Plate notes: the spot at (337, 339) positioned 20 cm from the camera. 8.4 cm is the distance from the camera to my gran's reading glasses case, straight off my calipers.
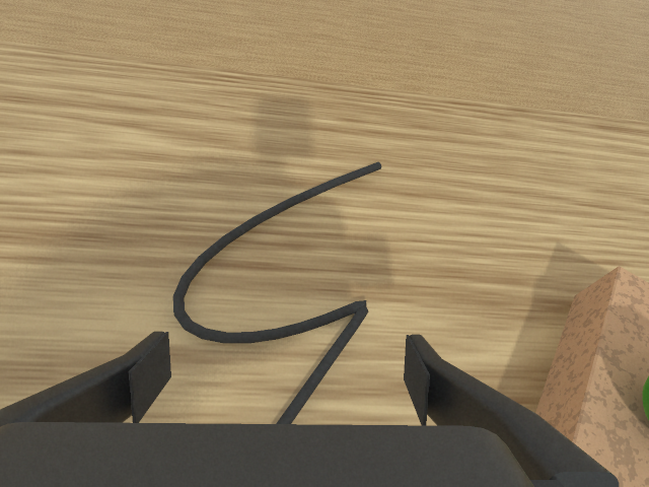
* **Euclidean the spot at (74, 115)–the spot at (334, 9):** 203 cm
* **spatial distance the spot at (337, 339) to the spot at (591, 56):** 258.2 cm
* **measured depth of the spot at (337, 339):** 20 cm
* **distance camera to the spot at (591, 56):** 209.5 cm
